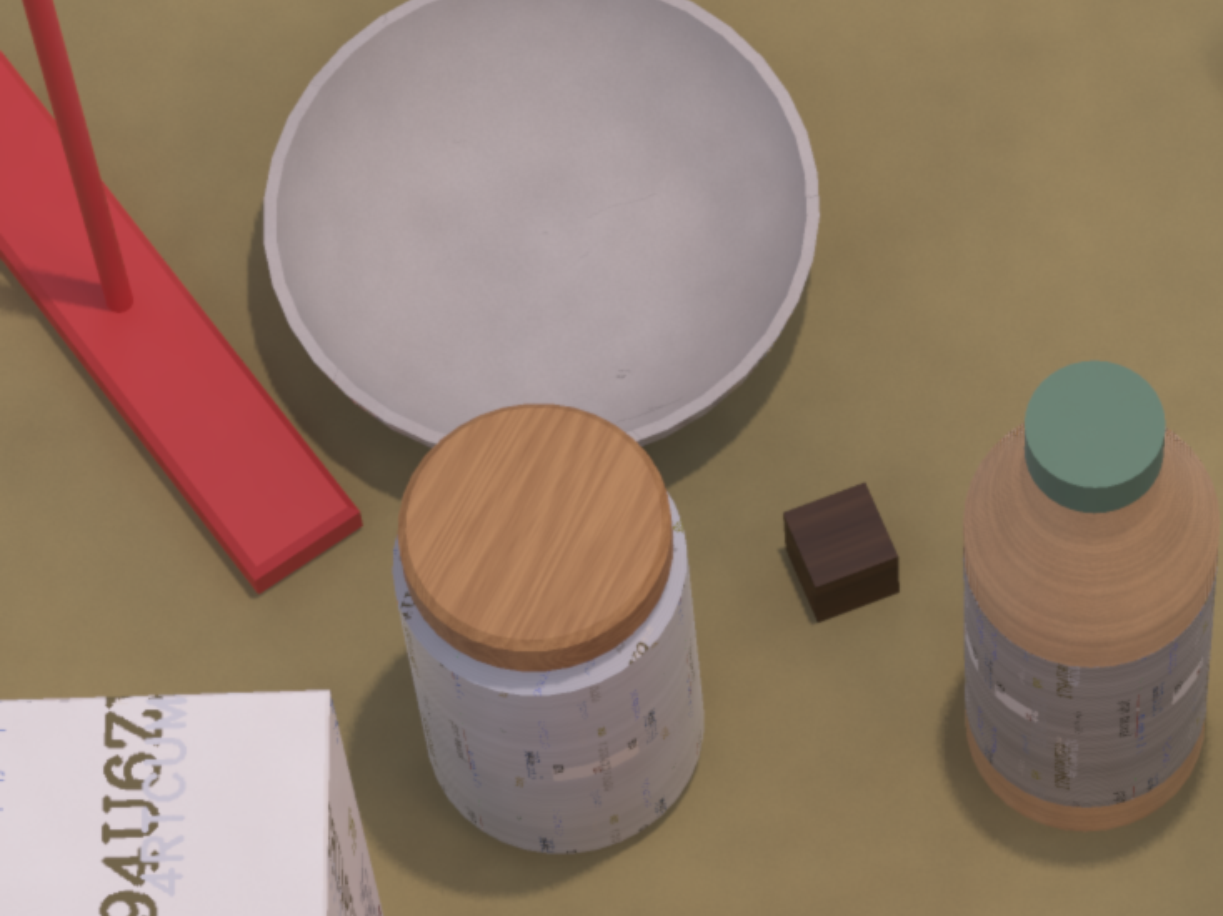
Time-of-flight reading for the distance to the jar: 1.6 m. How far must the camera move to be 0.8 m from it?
0.8 m
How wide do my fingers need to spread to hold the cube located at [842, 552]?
about 0.03 m
